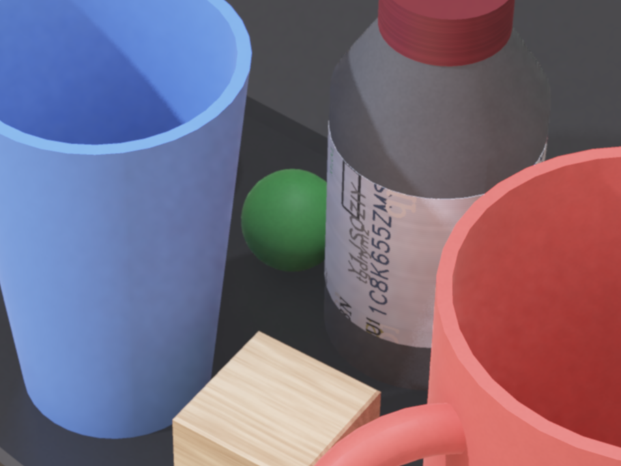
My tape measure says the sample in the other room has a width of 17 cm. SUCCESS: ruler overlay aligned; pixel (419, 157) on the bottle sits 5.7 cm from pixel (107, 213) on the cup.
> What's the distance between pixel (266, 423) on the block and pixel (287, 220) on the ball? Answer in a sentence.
Measured in 3D, the distance from pixel (266, 423) on the block to pixel (287, 220) on the ball is 6.2 cm.
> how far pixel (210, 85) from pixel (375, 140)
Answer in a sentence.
Between pixel (210, 85) and pixel (375, 140), the distance is 3.2 cm.
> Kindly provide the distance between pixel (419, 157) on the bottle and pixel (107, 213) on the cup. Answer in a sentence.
In the real scene, pixel (419, 157) on the bottle and pixel (107, 213) on the cup are separated by 5.7 cm, point to point.
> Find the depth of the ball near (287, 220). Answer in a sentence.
Seen from the camera, the ball near (287, 220) lies at a depth of 47.2 cm.
